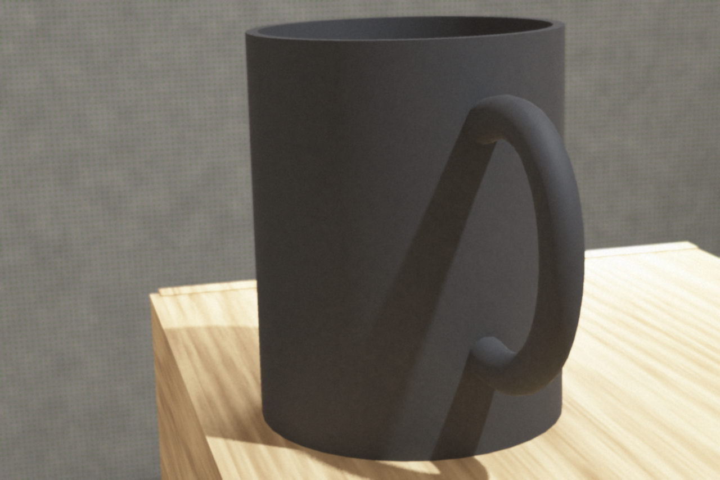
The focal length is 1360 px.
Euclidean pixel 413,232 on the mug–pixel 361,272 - 1.6 cm
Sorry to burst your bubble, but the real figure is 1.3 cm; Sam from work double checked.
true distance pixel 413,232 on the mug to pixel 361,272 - 1.3 cm
